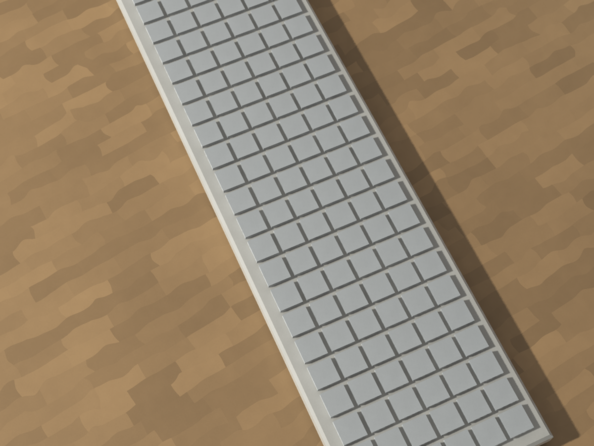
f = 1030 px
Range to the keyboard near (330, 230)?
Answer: 687 mm
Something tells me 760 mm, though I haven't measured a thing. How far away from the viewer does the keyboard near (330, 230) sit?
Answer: 687 mm
